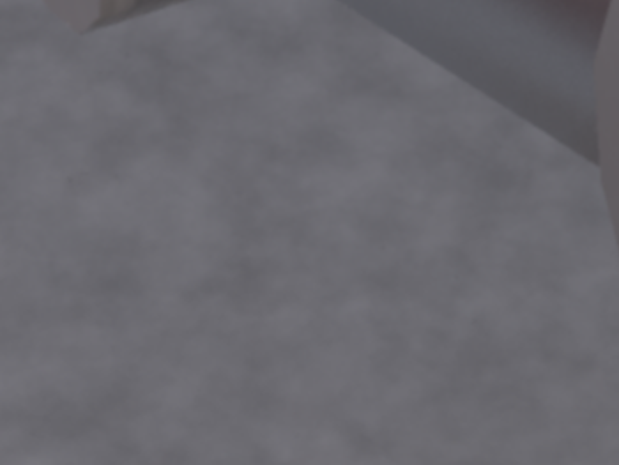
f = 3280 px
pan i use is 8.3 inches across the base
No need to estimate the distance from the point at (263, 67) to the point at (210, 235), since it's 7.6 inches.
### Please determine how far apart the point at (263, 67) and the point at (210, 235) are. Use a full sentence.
A straight line from the point at (263, 67) to the point at (210, 235) would be 7.6 inches long.

